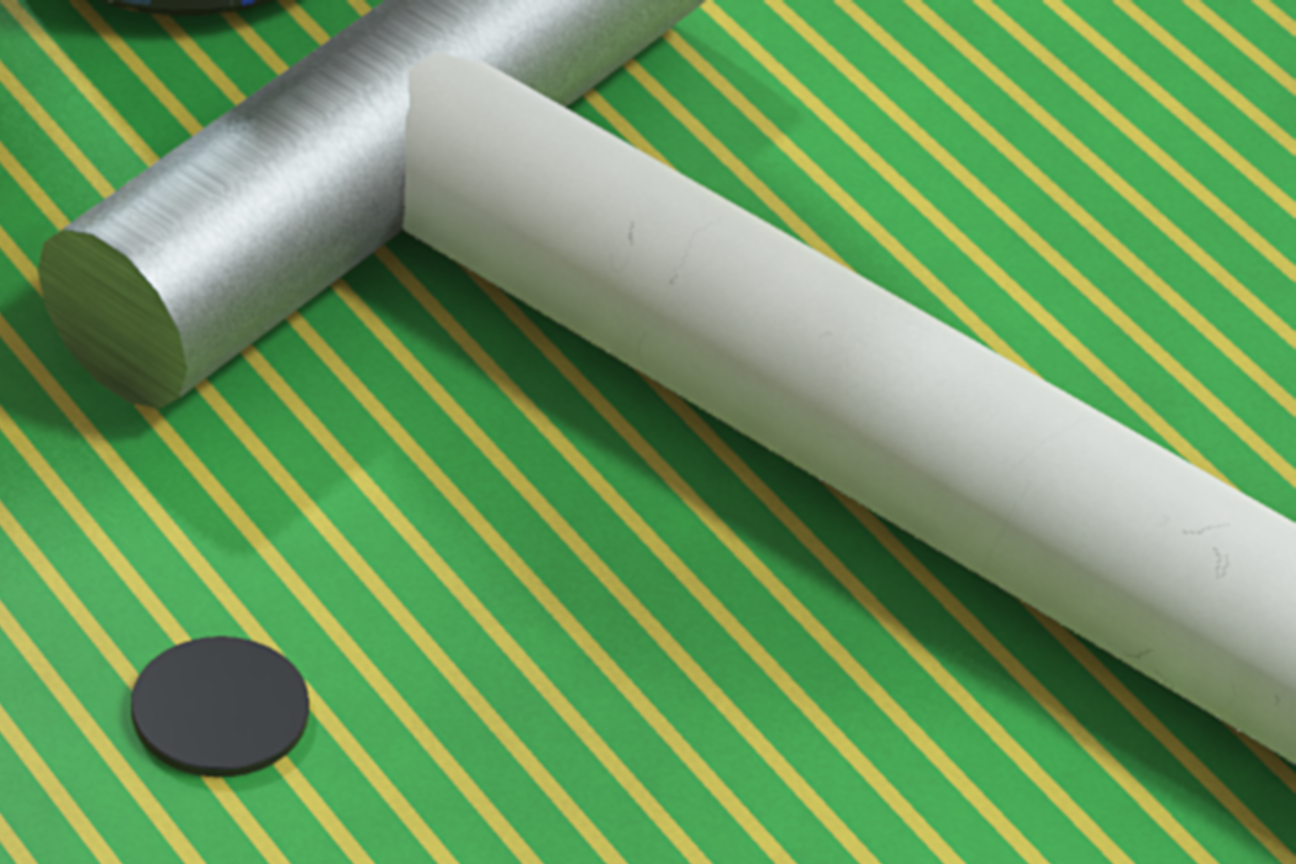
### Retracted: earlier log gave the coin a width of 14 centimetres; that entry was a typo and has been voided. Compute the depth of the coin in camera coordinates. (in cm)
50.8 centimetres.

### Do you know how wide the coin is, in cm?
2.2 centimetres.

